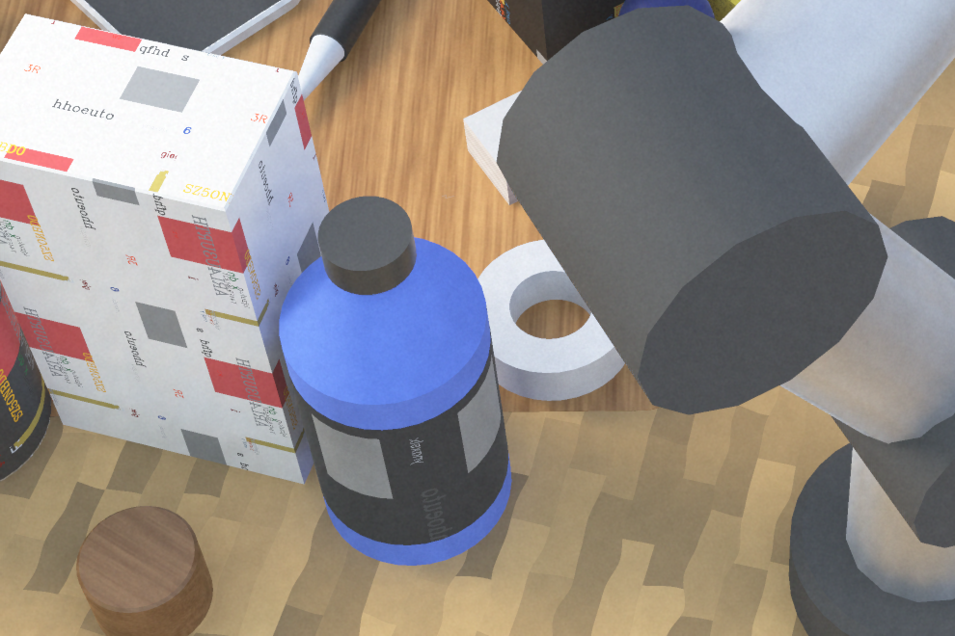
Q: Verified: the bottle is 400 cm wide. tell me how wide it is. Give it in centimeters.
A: Roughly 6.7 cm. The 400 cm figure must have the wrong number or unit.
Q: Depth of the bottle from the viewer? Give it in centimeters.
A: 75.5 cm
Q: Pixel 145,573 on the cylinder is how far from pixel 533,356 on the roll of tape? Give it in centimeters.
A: 16.3 cm
